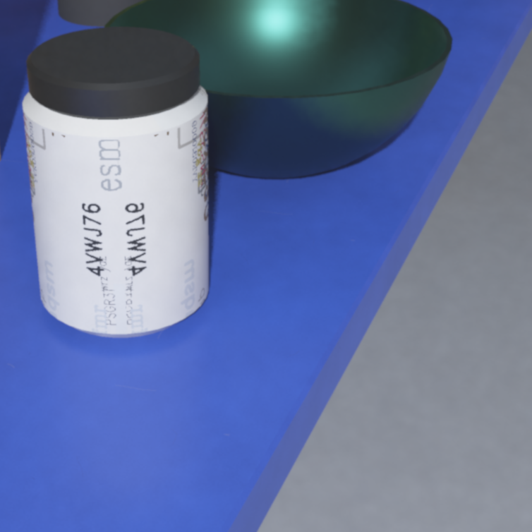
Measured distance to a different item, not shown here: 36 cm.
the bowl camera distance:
70 cm
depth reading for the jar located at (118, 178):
43 cm
